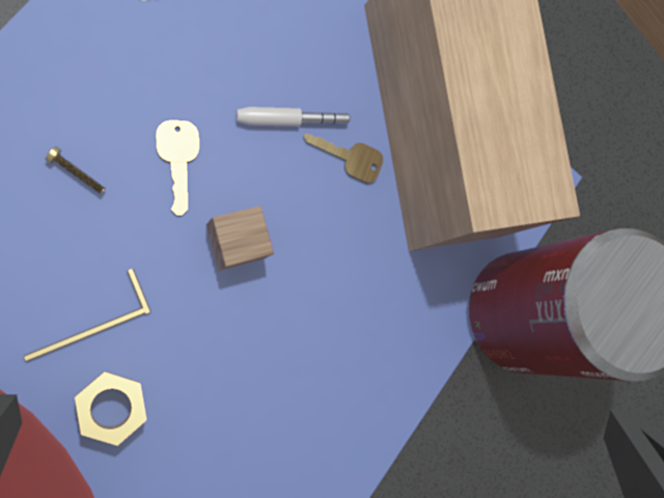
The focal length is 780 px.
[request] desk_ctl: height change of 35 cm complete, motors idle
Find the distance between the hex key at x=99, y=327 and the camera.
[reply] Roughly 40.5 cm from the viewpoint.
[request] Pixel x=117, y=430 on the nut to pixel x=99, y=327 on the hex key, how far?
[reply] Looks like 5.4 cm.
